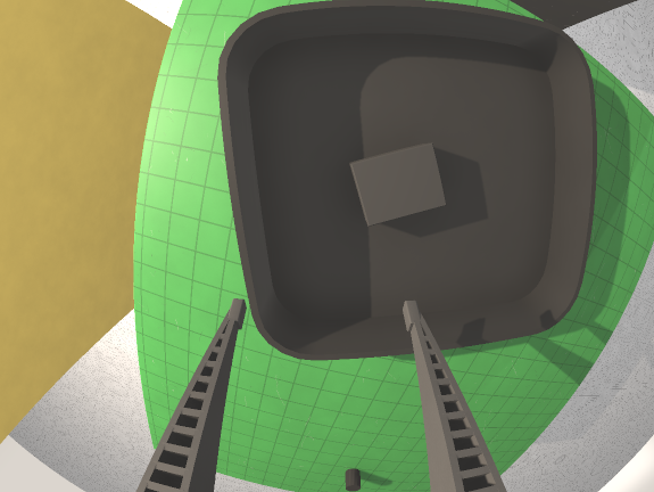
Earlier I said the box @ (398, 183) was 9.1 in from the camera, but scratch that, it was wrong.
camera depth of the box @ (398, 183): 8.2 in
